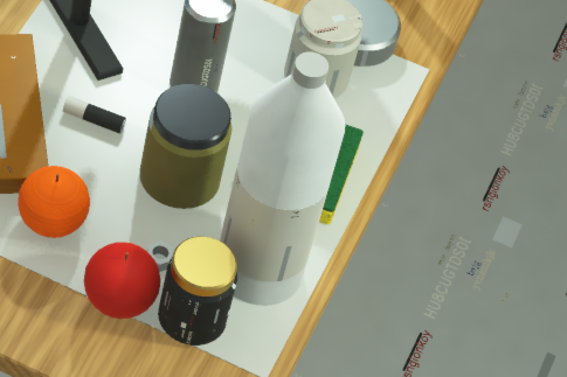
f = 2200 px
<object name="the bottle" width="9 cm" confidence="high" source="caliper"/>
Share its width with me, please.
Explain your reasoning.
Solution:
Physical size ≈ 9.0 cm, as given
So the width is 9.0 cm.
